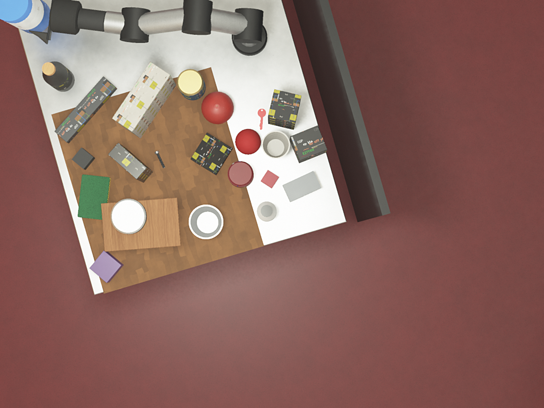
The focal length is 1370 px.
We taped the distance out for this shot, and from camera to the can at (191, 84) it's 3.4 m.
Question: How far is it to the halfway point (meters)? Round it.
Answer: 1.7 m

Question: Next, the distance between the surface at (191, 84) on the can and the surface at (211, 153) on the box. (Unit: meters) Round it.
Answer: Roughly 0.2 m

